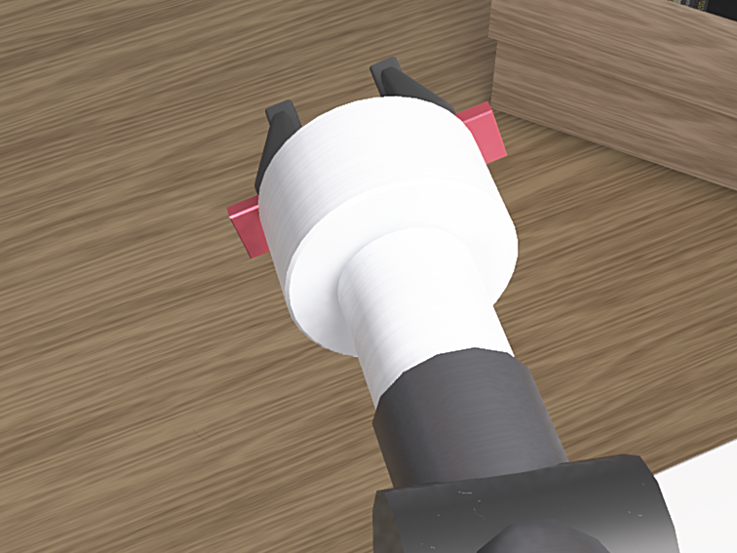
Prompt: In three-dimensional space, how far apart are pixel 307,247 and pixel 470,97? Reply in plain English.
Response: It's about 186.7 cm.

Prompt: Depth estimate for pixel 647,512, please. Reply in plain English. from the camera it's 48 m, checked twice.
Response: About 48.2 cm, going by the photo. Is 48 m a typo?

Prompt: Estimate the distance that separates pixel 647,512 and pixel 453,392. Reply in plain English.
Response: Somewhere around 7 cm.

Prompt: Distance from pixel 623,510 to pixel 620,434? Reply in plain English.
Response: About 158.8 cm, straight-line.

